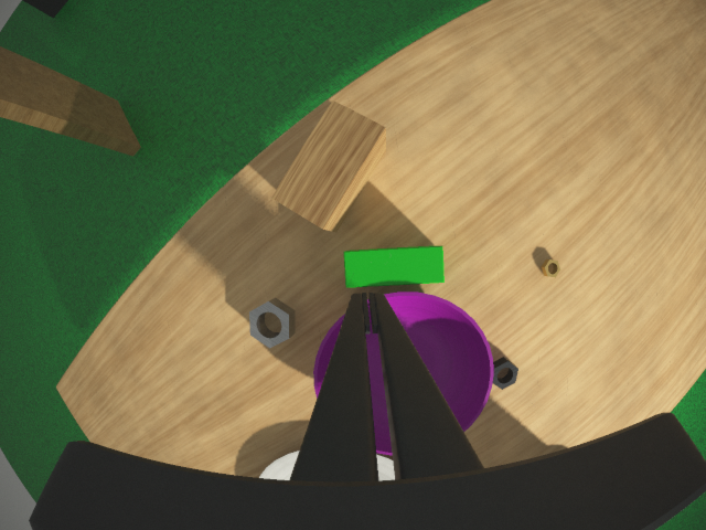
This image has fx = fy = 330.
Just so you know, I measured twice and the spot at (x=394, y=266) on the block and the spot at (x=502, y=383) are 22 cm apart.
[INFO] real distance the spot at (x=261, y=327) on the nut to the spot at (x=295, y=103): 145.8 cm
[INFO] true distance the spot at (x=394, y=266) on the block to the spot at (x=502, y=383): 22 cm
